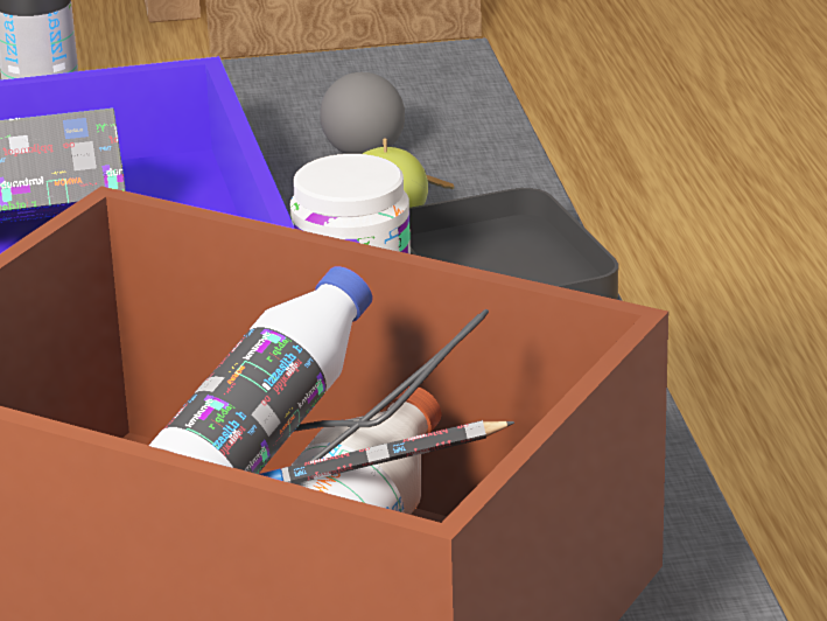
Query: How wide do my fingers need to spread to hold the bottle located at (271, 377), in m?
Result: 0.05
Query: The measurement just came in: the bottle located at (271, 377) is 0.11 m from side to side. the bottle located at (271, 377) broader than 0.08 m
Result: Yes.
